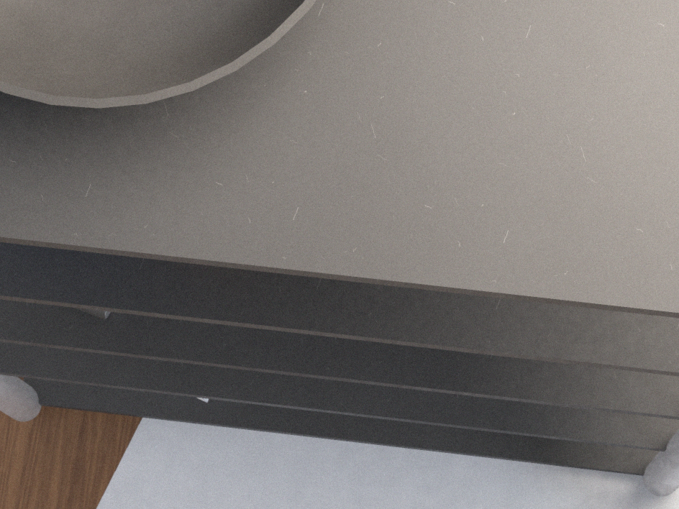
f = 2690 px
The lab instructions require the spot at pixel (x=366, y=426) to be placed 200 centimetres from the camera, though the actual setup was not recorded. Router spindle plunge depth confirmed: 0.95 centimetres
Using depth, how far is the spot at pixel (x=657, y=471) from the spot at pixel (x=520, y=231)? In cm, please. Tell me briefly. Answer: Close to 53.1 centimetres.
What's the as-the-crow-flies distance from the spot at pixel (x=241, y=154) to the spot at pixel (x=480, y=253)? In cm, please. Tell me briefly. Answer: The distance is about 8.4 centimetres.
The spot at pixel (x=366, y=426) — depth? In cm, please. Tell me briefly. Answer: Somewhere near 146.6 centimetres.
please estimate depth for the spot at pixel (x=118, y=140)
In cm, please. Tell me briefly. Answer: I'd estimate 87.4 centimetres.
